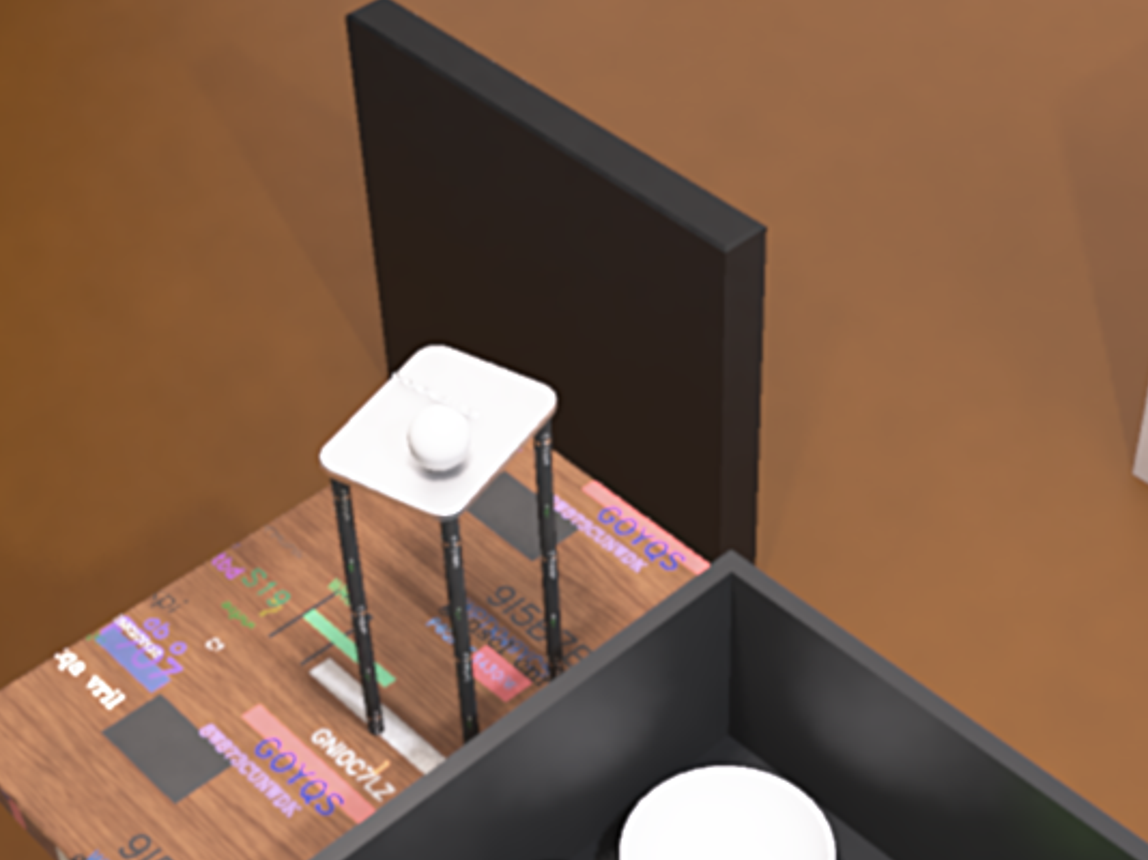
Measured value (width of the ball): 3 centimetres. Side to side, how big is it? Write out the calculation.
Actual span ≈ 3.0 cm, as given
Answer: 3.0 cm
